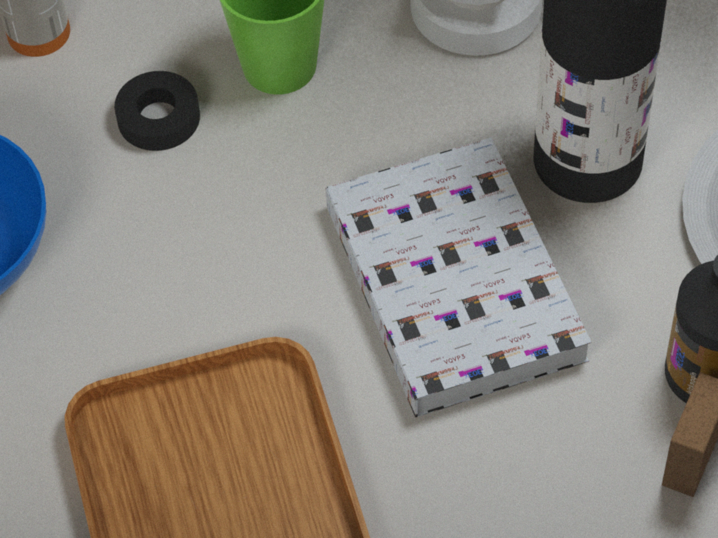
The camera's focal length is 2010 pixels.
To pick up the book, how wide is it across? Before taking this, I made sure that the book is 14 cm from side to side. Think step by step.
Real span = 14.0 cm (your figure)
So the width is 14.0 cm.
